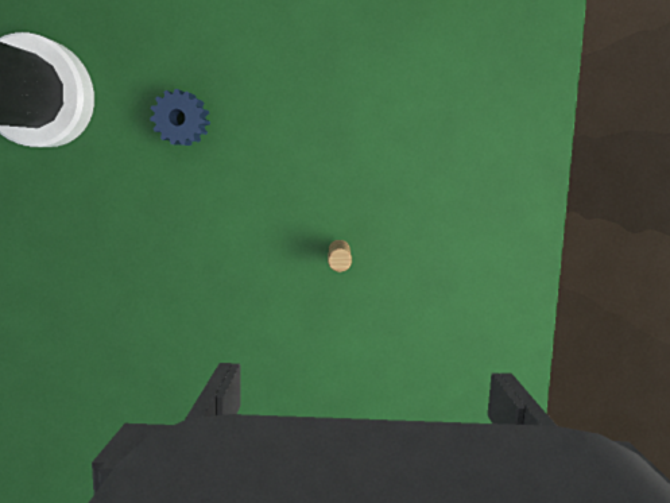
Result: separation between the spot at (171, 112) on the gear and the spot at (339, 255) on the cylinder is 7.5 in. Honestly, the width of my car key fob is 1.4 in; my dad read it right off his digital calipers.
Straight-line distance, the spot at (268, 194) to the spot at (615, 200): 29.1 in.
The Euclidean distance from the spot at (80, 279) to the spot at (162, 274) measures 3.2 in.
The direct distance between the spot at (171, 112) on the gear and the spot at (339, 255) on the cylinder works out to 7.5 in.
